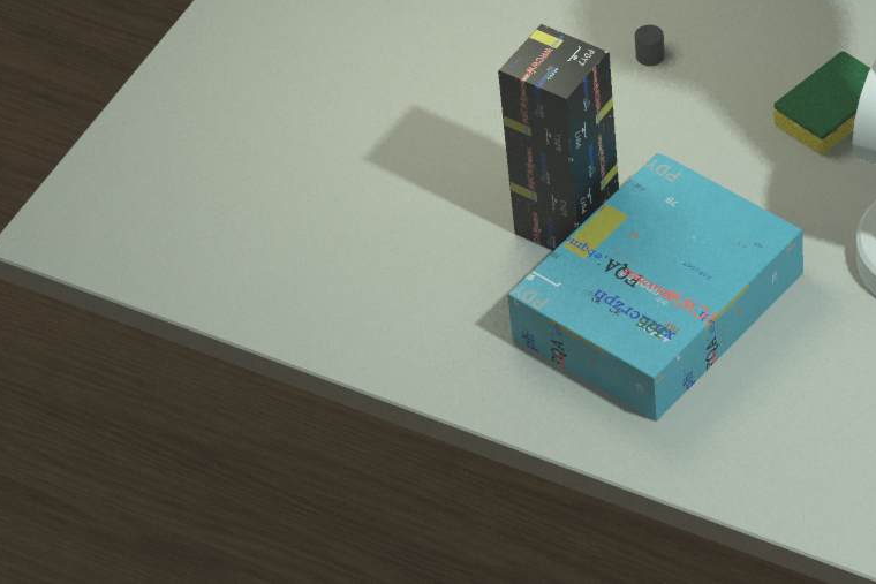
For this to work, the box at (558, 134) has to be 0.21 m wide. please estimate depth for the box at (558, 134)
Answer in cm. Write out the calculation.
Physical size ~ 9.5 cm
Opposite edges: (505, 141), (614, 131)
Apparent size = sqrt((614 - 505)**2 + (141 - 131)**2) = 109 px
Focal length ~ 3670 px
Distance from the camera = focal length * physical size / apparent size = 3670 * 9.5 / 109 = 319.9 cm
